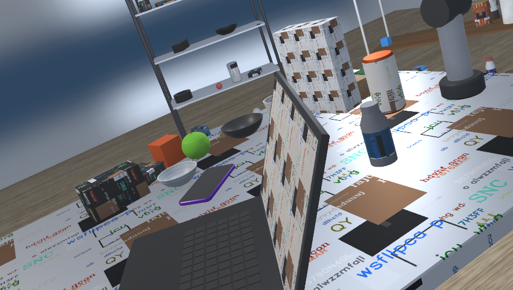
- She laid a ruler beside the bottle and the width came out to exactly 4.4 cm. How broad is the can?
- 6.4 cm
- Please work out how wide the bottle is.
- The stated value is 4.4 cm.
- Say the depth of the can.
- That's 101 cm.
